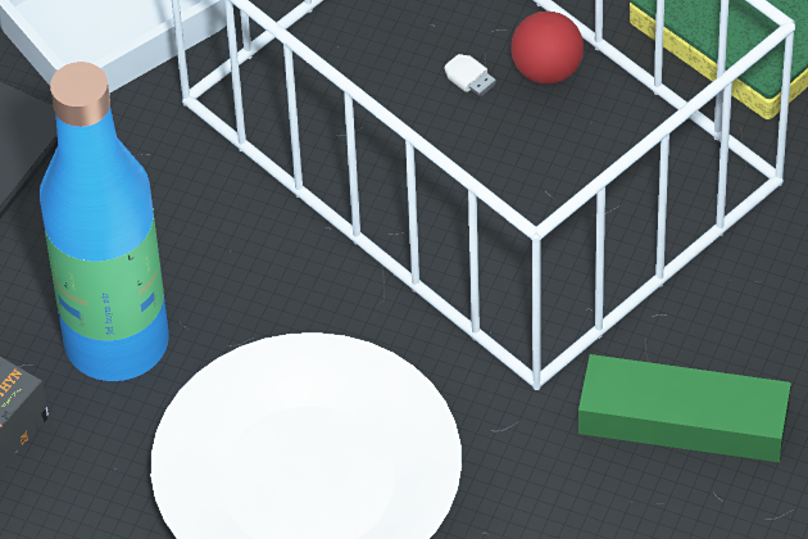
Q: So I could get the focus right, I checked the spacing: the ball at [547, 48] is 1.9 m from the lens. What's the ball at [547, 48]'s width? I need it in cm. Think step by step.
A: Depth ≈ 190.0 cm (from the question)
Edges: (511, 48), (582, 48)
Span in pixels = 582 − 511 = 71 px
Focal length ≈ 4190 px
Actual span = depth × span in pixels ÷ focal length = 190.0 × 71 ÷ 4190 = 3.2 cm
